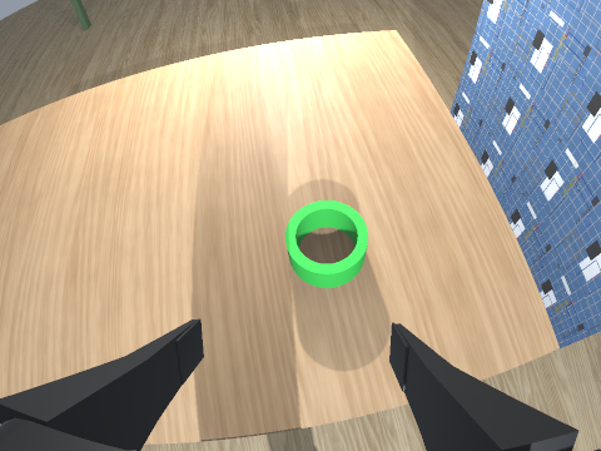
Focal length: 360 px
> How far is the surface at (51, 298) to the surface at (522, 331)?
Roughly 688 mm.
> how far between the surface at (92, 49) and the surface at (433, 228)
Roughly 2758 mm.
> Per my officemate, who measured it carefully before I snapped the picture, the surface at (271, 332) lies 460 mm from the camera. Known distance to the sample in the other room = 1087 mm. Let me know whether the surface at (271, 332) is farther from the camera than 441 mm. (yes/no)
Yes.
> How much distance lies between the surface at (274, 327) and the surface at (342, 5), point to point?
Roughly 2505 mm.
